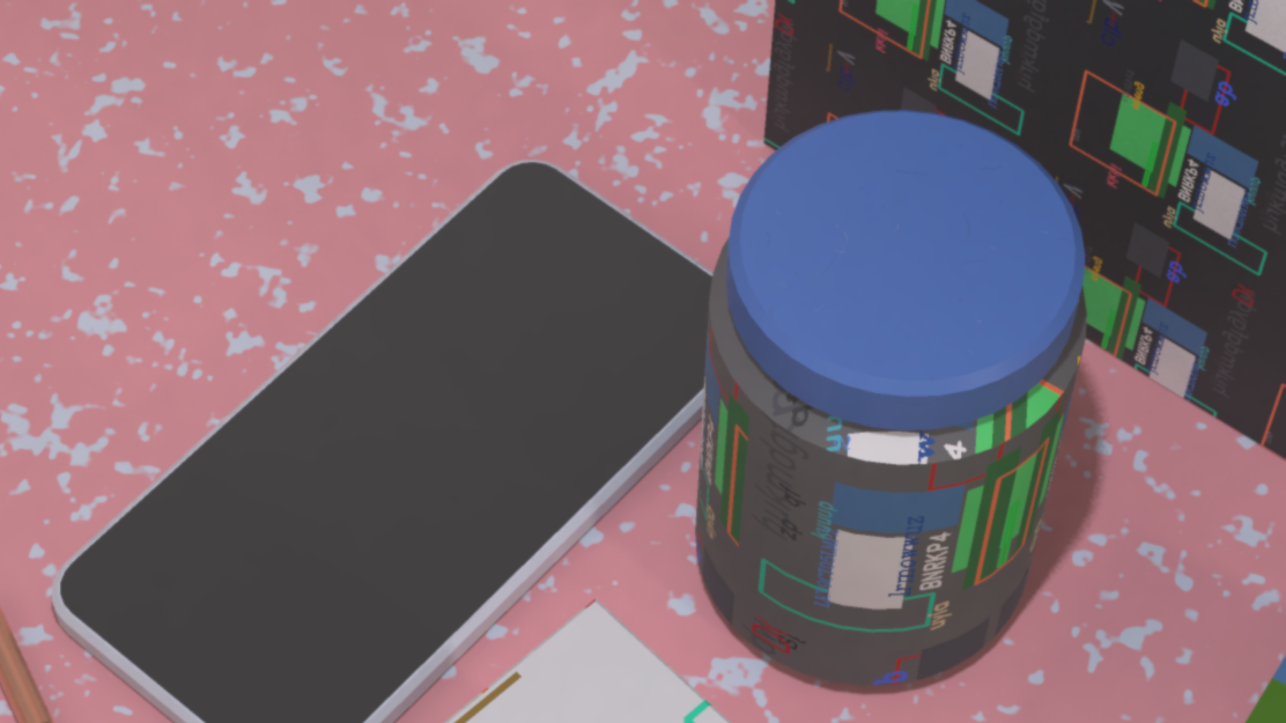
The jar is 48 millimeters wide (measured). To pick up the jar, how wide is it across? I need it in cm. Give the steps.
Real span = 4.8 cm (given)
There's nothing to calculate: the width is 4.8 cm.
